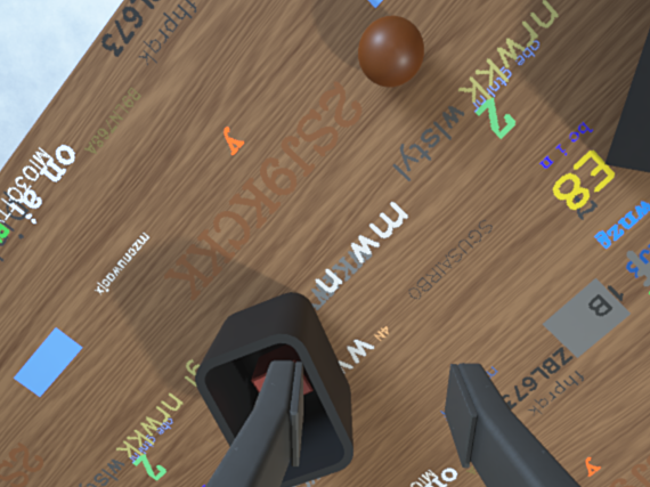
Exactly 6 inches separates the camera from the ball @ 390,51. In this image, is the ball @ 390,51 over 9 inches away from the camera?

no

